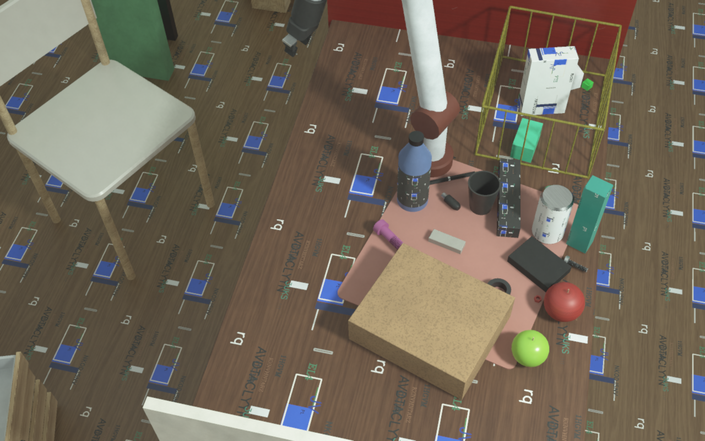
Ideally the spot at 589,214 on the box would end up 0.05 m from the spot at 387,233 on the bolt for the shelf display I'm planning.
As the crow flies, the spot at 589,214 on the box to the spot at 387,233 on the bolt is 0.4 m.
